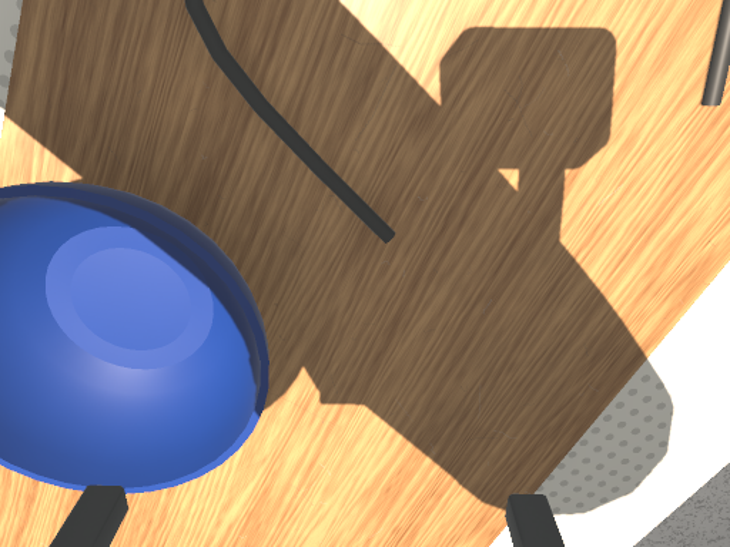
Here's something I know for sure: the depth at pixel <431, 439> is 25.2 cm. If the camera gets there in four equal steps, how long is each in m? 0.063
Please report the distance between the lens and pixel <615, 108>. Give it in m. 0.185
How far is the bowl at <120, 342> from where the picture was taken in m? 0.22
